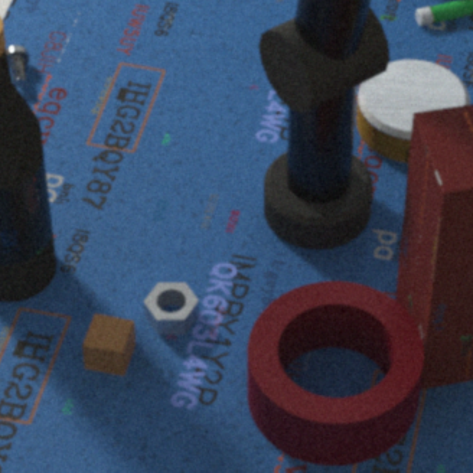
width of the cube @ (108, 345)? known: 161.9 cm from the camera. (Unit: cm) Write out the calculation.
Distance from the camera = 161.9 cm (as stated)
Endpoints: (86, 340), (133, 349)
Size in the image = √((133 − 86)² + (349 − 340)²) = 48 px
Focal length ≈ 1800 px
True size = distance from the camera × size in the image / focal length = 161.9 × 48 / 1800 = 4.3 cm
